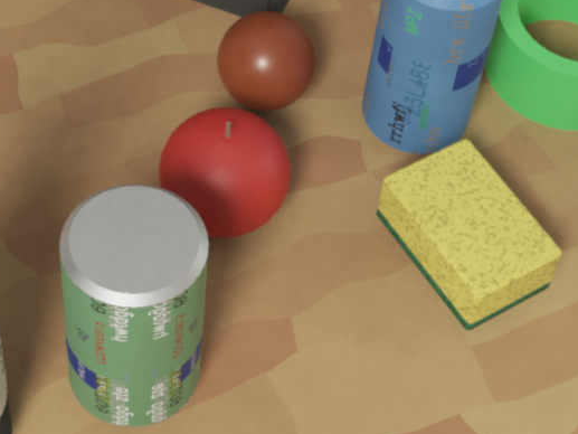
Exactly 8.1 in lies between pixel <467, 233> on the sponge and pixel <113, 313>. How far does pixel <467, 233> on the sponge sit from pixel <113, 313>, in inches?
8.1
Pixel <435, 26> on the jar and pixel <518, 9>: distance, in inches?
5.6
